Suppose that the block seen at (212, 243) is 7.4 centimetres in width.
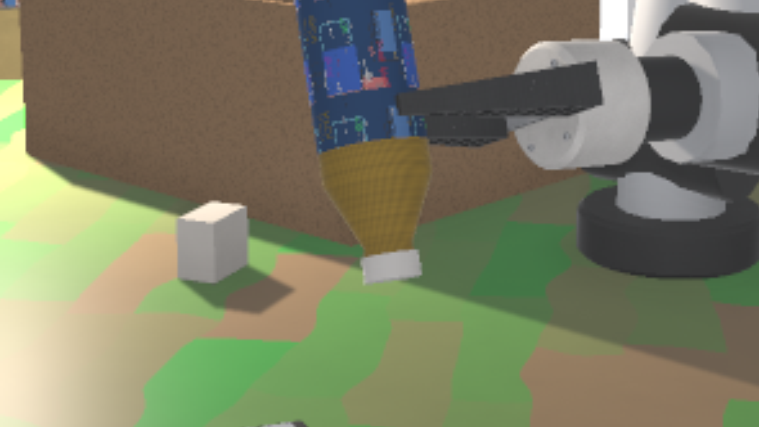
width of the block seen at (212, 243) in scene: 7.4 centimetres
